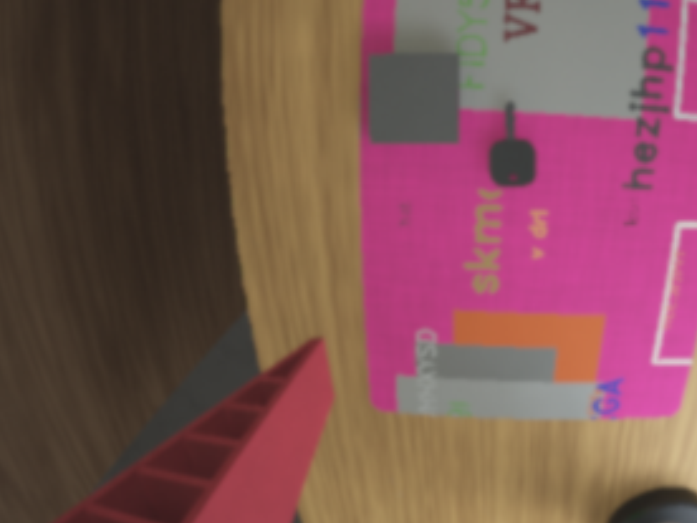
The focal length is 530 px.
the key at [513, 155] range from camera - 283 millimetres
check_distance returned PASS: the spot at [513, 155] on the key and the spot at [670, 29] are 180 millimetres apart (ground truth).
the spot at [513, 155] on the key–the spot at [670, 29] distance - 180 millimetres
